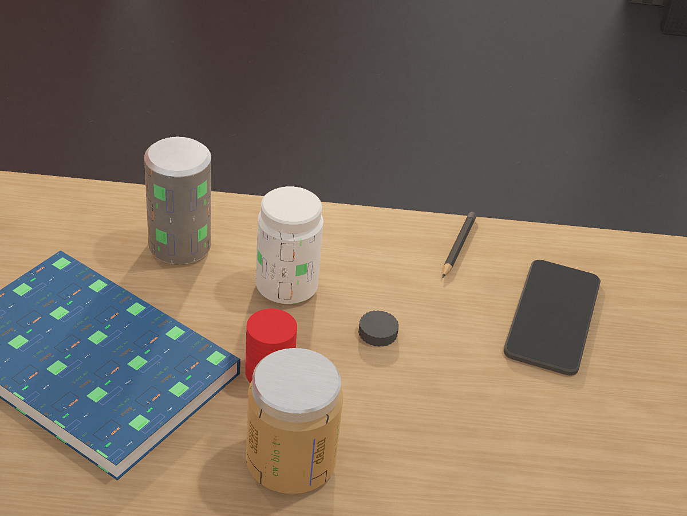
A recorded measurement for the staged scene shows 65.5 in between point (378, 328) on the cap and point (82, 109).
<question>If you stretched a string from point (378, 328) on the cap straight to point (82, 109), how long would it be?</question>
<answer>65.5 in</answer>
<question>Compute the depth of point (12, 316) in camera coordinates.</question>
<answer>about 35 in</answer>
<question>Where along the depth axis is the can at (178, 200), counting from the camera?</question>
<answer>about 36.5 in</answer>
